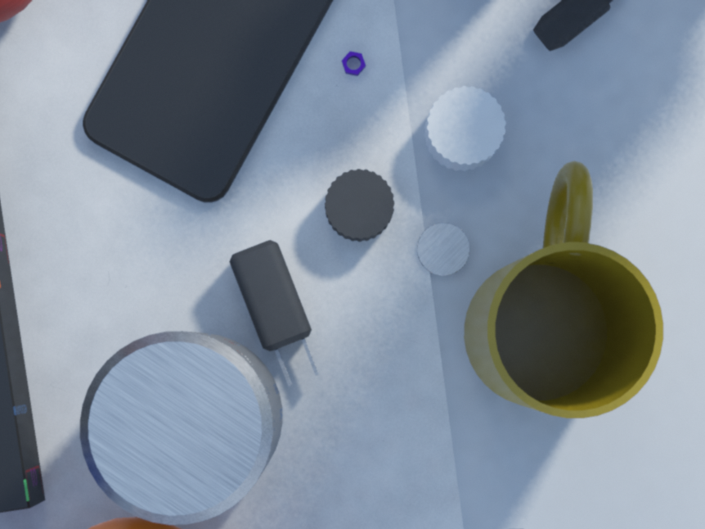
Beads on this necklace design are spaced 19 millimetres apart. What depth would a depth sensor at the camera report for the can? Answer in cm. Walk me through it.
True size ≈ 7.3 cm
Endpoints: (94, 378), (262, 471)
Size in the image = √((262 − 94)² + (471 − 378)²) = 192 px
Focal length ≈ 1580 px
Depth = focal length × true size / size in the image = 1580 × 7.3 / 192 = 60.1 cm
